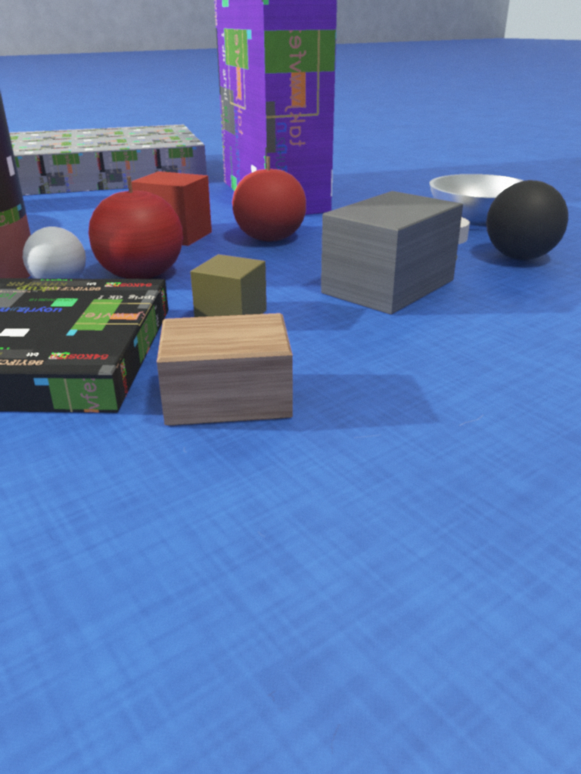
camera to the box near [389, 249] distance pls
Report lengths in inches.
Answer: Close to 14.9 inches.
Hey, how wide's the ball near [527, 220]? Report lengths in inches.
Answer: The ball near [527, 220]: about 2.1 inches.
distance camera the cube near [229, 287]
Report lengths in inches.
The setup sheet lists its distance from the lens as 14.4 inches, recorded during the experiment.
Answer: That's given as 14.4 inches.
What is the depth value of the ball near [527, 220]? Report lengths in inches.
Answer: That's 17.6 inches.
